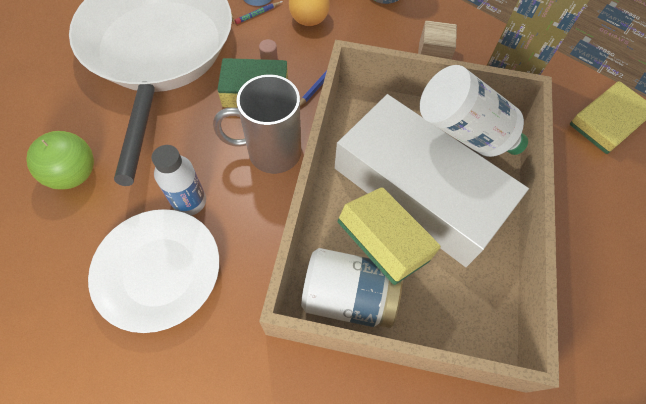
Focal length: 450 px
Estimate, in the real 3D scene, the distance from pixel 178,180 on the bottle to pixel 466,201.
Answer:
33.6 centimetres
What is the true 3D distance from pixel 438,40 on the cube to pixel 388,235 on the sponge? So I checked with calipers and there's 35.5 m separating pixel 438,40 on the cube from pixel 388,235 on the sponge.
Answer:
I think there's been a mix-up: it looks like 35.5 centimetres, not 35.5 m.
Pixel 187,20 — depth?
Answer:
74.2 centimetres
